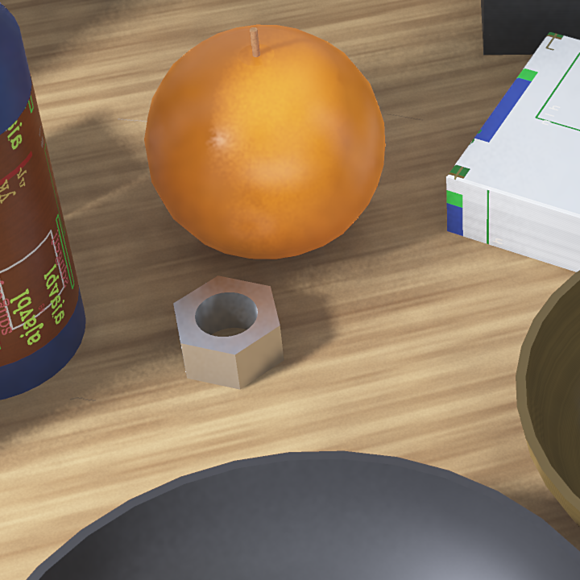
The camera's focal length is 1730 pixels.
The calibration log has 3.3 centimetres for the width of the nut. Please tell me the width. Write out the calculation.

Real size = 3.3 cm (as stated)
So the width is 3.3 cm.
